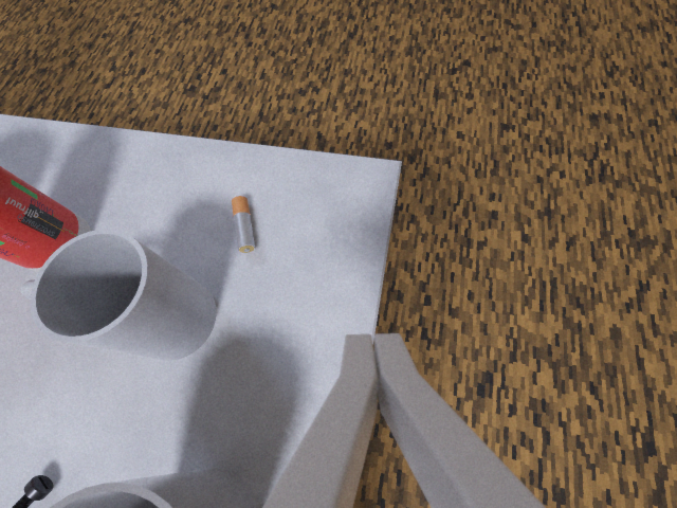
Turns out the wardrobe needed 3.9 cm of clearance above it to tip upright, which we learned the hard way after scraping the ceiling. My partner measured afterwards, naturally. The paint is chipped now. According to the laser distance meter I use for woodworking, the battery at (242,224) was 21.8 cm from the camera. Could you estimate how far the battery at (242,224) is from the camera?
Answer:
21.8 cm
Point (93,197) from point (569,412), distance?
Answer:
75.1 cm
